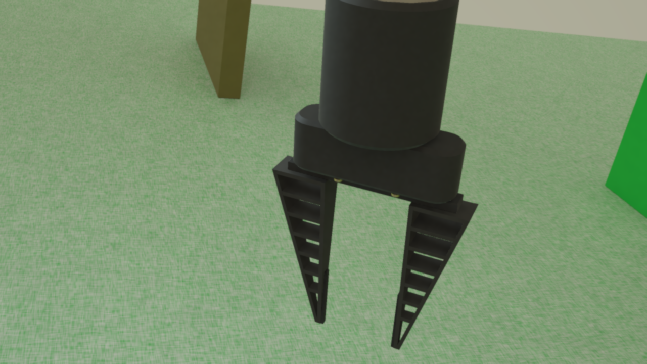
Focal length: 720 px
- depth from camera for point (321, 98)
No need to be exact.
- 15 inches
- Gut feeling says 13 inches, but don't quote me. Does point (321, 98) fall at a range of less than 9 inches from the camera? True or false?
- false
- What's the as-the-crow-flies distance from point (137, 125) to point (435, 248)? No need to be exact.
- 94 inches
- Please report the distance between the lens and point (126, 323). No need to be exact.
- 65 inches
